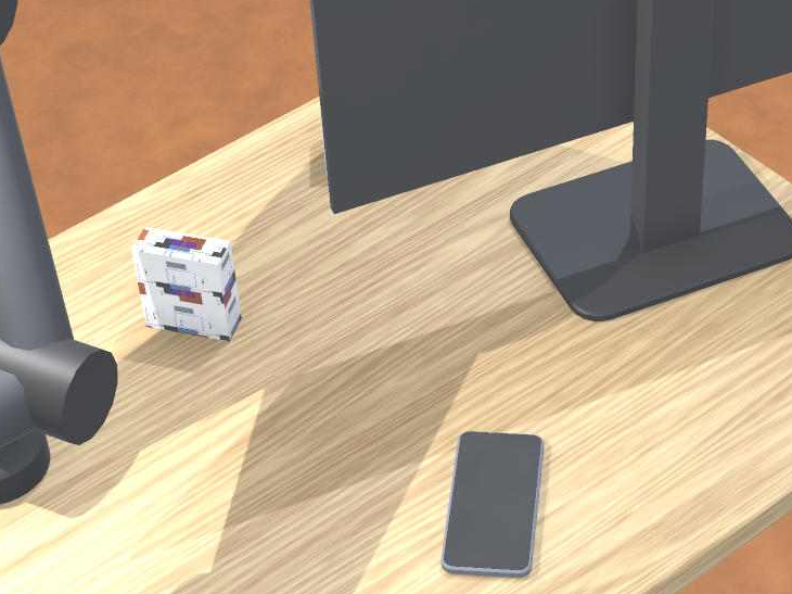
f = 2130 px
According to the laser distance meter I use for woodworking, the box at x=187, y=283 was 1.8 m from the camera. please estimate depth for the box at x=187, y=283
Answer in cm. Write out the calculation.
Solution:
Depth ≈ 180.0 cm (given)
There's nothing to calculate: the depth is 180.0 cm.
